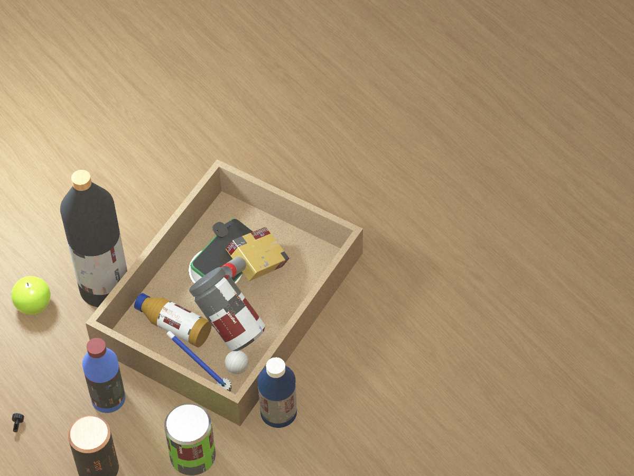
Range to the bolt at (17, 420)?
8.7 feet.
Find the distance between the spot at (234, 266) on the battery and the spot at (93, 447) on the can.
1.4 feet.
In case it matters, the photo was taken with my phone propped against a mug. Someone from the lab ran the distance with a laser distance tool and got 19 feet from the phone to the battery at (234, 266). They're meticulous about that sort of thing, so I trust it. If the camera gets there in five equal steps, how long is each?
3.8 feet.
